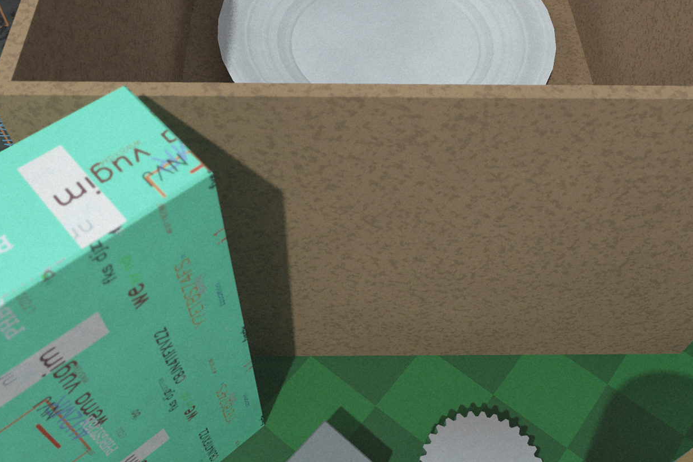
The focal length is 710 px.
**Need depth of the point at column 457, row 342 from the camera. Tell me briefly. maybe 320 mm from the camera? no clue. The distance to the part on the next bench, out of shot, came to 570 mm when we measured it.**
Depth: 324 mm.

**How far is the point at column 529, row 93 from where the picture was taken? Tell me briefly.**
Somewhere near 196 mm.

